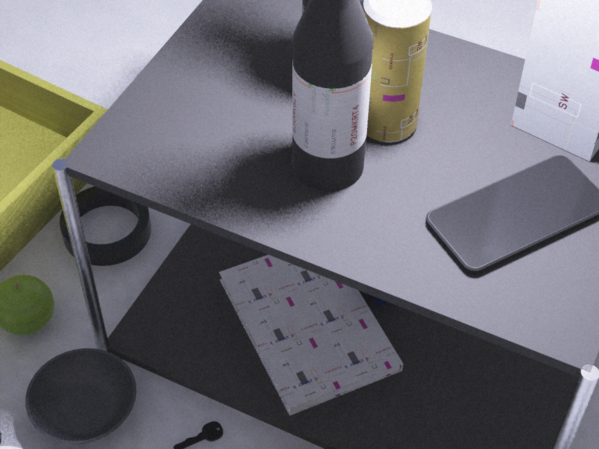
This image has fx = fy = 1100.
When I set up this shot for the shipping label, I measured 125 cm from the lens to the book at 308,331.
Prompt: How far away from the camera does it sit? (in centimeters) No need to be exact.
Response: 125 cm

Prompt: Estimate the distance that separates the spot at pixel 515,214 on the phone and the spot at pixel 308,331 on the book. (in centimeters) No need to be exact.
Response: 35 cm

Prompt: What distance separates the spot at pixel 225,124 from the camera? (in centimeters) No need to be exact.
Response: 106 cm

